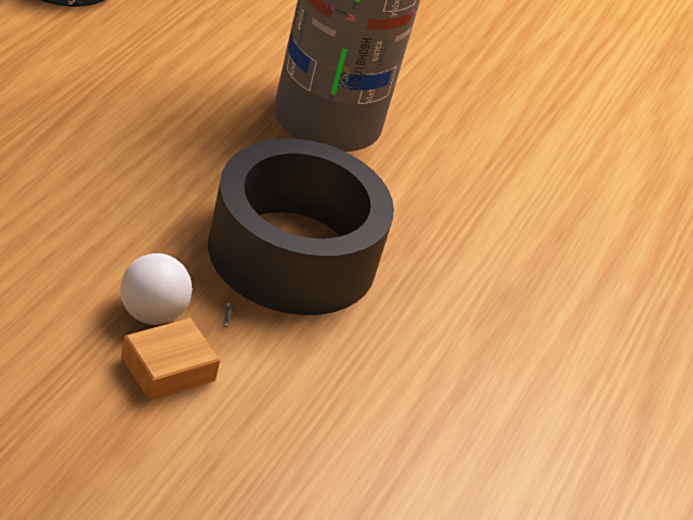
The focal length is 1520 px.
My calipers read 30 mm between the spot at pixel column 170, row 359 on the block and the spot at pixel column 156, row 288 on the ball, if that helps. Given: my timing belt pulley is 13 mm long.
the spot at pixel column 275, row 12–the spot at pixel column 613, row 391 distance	289 mm
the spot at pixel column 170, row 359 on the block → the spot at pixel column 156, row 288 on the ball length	30 mm
